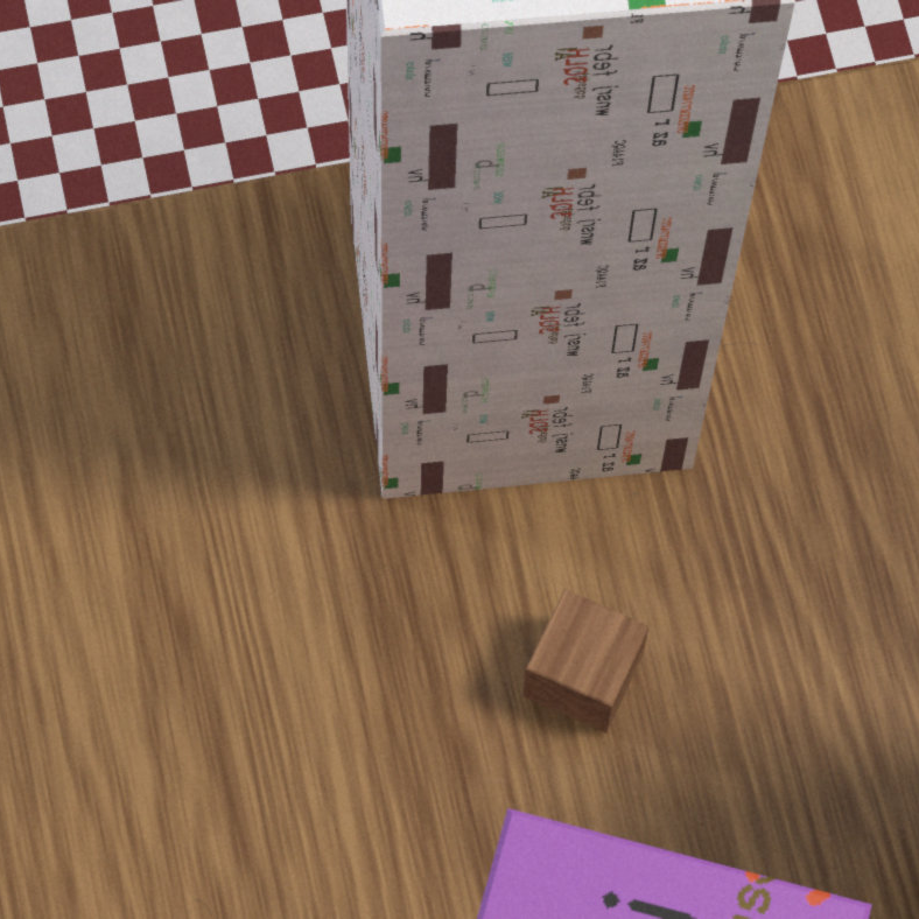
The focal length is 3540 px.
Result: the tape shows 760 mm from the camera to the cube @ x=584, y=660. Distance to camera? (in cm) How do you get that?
Depth = 76.0 cm (as stated)
So the depth is 76.0 cm.
